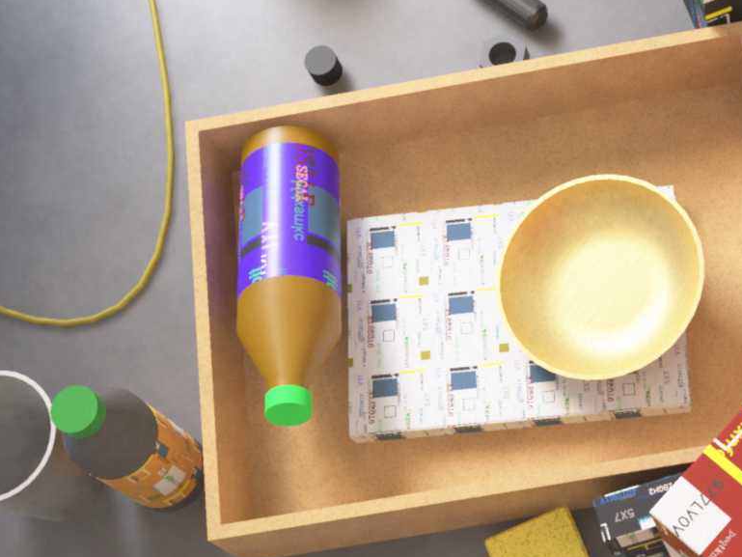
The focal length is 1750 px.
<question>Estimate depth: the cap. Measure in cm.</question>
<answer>128.6 cm</answer>
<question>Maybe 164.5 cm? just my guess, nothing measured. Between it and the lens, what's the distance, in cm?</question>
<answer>128.6 cm</answer>
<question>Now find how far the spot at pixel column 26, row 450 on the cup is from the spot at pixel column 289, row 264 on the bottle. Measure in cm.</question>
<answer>24.6 cm</answer>
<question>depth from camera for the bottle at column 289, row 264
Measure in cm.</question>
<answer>115.2 cm</answer>
